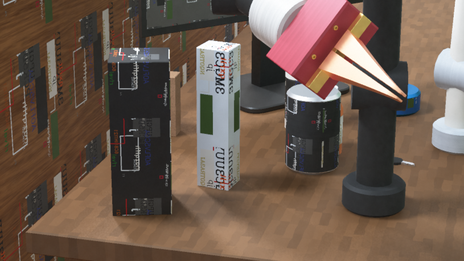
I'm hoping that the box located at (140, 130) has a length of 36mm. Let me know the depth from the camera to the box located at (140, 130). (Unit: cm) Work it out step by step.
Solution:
Physical size: about 20.4 cm
Edge pixels: (138, 48), (141, 215)
Apparent size = sqrt((141 - 138)^2 + (215 - 48)^2) = 167 px
Focal length: about 1000 px
Distance = focal length * physical size / apparent size = 1000 * 20.4 / 167 = 122.2 cm
